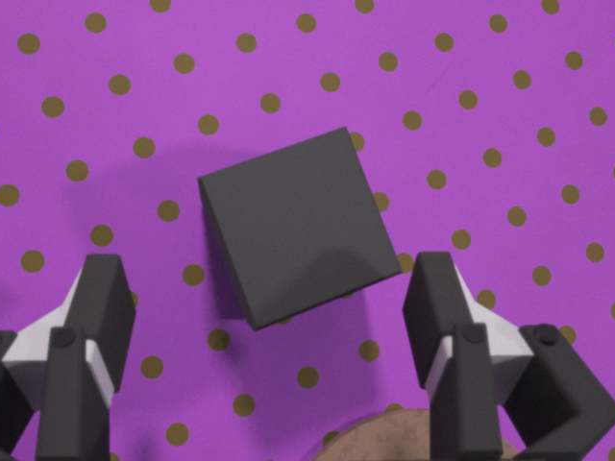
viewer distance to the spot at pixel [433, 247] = 7.7 inches.
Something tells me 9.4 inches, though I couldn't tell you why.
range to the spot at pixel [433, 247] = 7.7 inches.
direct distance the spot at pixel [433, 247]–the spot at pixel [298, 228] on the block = 2.8 inches.
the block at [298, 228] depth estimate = 5.6 inches.
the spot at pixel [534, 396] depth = 4.4 inches.
